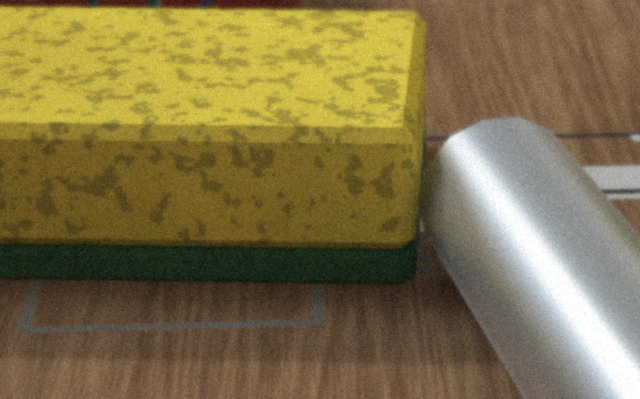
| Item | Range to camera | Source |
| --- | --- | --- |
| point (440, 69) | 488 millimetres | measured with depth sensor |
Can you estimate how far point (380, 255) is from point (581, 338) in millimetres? about 87 millimetres
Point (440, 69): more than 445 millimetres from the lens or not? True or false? true
